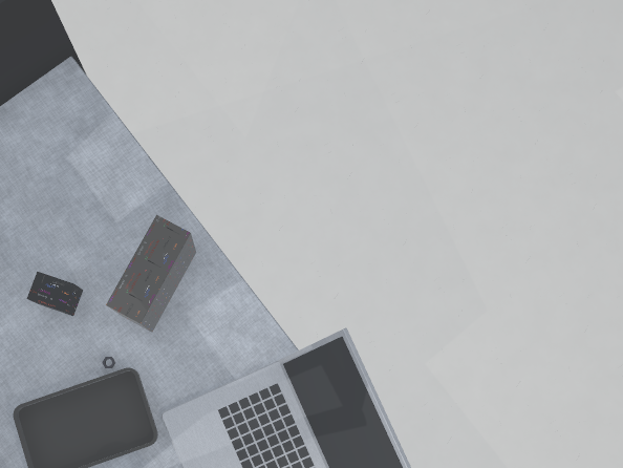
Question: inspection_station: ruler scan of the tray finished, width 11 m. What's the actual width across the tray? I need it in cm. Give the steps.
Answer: 11 m can't be right, so I'll go by the picture.
Depth ≈ 150.3 cm
Edge pixels: (71, 386), (98, 462)
Apparent size = √((98 - 71)² + (462 - 386)²) = 81 px
Focal length ≈ 890 px
Actual size = depth · apparent size / focal length = 150.3 · 81 / 890 = 13.7 cm
